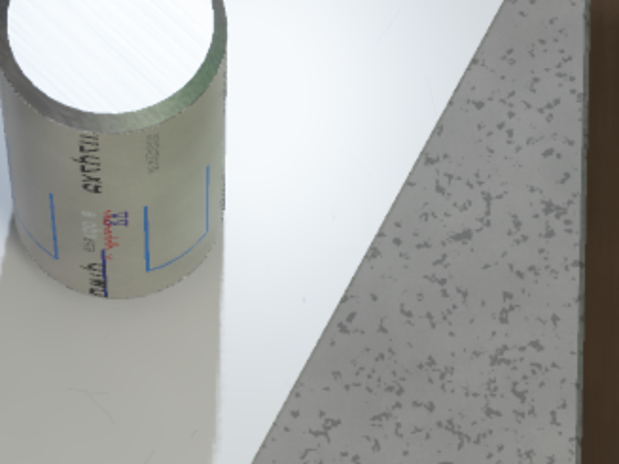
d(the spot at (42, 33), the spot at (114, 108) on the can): 3.1 centimeters.
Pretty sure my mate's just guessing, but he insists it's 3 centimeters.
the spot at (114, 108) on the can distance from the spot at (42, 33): 3.1 centimeters.
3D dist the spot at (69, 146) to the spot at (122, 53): 3.1 centimeters.
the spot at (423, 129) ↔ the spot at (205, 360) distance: 10.5 centimeters.
